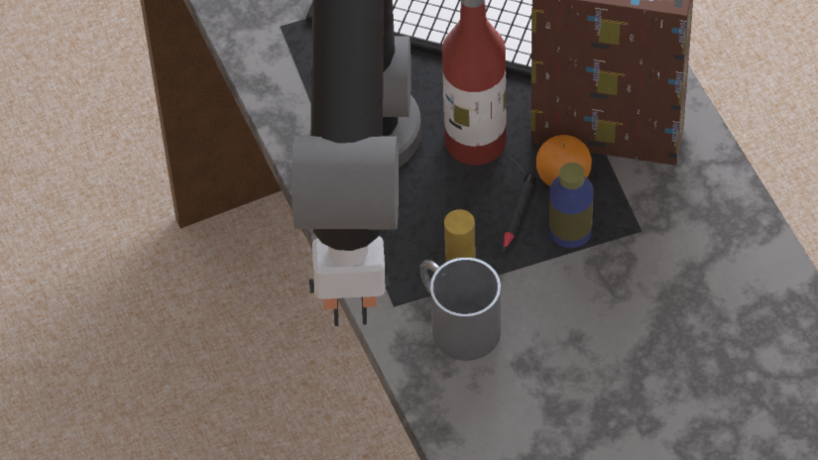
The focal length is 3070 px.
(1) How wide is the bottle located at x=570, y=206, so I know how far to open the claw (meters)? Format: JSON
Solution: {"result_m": 0.05}
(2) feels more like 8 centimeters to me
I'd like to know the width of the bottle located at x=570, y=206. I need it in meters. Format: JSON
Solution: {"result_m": 0.05}
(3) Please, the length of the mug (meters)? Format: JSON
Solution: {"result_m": 0.12}
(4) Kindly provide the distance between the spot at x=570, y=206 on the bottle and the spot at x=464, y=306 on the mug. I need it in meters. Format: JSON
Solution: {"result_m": 0.17}
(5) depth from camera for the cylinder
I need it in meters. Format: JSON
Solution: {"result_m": 3.63}
